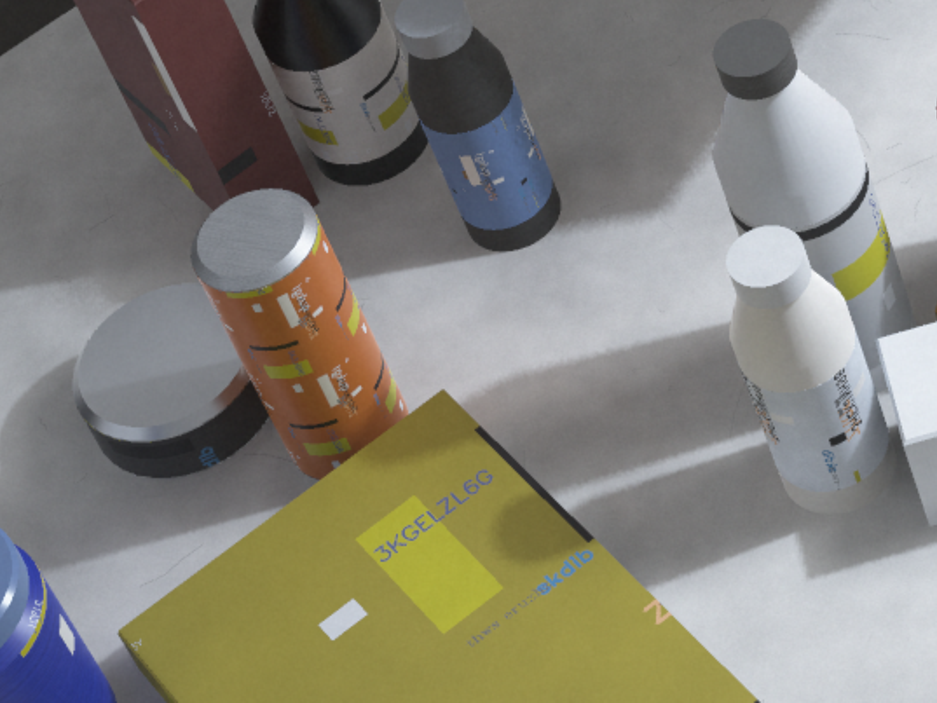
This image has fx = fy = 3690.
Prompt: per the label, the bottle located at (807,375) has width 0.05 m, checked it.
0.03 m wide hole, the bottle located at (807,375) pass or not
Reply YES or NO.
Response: NO

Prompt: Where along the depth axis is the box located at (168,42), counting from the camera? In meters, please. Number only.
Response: 1.72

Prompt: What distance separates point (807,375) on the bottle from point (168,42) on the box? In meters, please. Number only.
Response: 0.36

